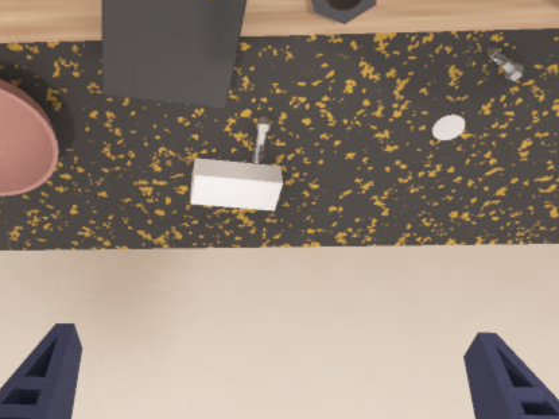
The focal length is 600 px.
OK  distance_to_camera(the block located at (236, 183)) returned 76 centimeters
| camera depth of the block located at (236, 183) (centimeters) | 76 |
